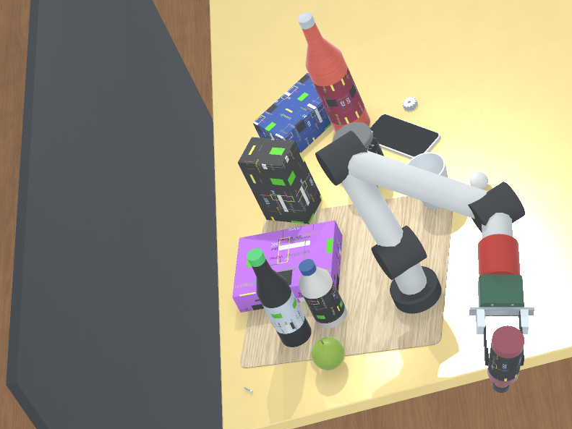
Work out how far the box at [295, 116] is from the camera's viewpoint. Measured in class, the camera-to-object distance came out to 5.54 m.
5.54 m

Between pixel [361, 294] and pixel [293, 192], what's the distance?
0.33 m

